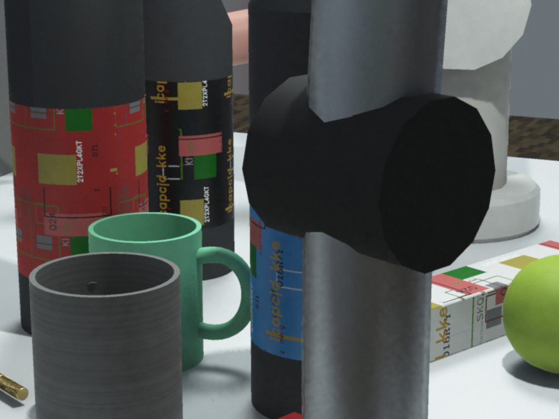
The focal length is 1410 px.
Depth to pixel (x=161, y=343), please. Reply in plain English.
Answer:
The camera is 71.5 centimetres from pixel (x=161, y=343).
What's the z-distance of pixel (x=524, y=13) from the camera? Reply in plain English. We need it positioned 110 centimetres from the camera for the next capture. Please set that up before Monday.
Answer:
Looks like 109.5 centimetres.
